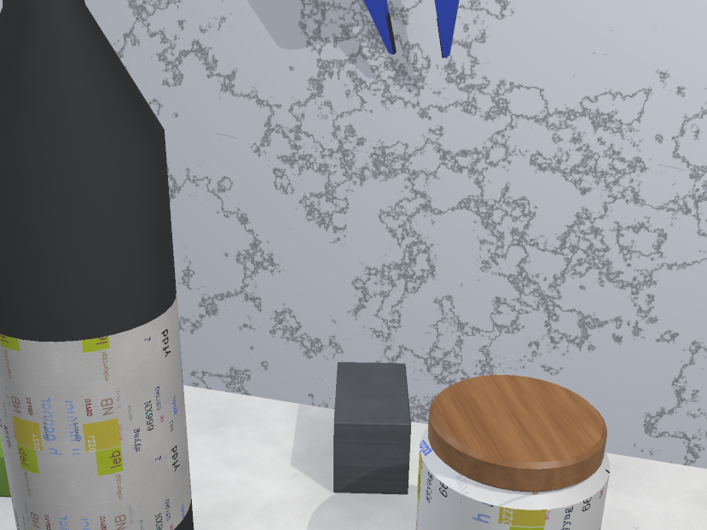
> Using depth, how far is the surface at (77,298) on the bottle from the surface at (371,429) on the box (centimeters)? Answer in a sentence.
A string stretched from the surface at (77,298) on the bottle to the surface at (371,429) on the box would measure 20.9cm.
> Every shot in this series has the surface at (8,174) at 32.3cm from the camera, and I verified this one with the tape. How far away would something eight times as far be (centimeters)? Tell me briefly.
That would be 258.4cm.
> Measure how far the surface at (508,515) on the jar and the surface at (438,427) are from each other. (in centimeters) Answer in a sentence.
The vector from the surface at (508,515) on the jar to the surface at (438,427) has a length of 4.8cm.
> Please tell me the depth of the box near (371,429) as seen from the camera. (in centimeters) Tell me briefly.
The camera is separated from the box near (371,429) by 49.1cm.
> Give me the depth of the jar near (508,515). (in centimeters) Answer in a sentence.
The z-distance from the camera to the jar near (508,515) is 35.5cm.
